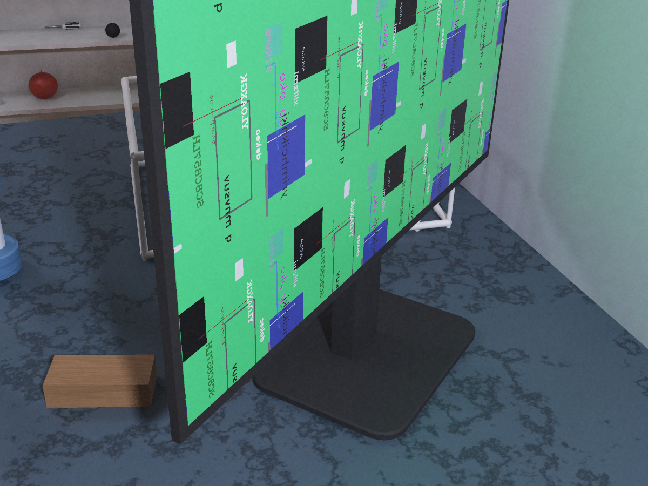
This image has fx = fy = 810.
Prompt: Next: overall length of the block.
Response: close to 10.4 centimeters

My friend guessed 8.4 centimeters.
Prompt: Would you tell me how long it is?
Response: Looks like 10.4 centimeters.

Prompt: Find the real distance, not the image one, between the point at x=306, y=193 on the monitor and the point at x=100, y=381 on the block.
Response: The distance is about 29.9 centimeters.

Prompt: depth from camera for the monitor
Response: 63.1 centimeters.

